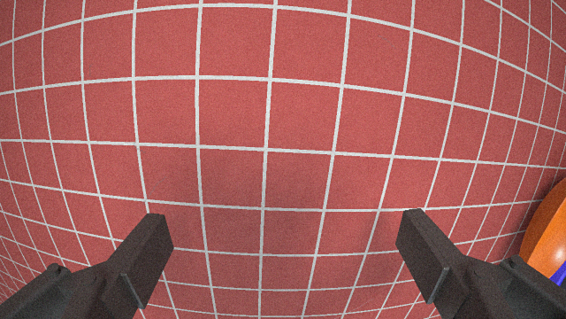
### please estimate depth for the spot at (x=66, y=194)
About 10.1 cm.

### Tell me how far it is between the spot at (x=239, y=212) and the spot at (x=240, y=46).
About 6.6 cm.

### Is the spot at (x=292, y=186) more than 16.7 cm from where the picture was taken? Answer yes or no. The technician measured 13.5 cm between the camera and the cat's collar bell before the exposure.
No.

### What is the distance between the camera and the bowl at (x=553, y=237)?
About 13.5 cm.

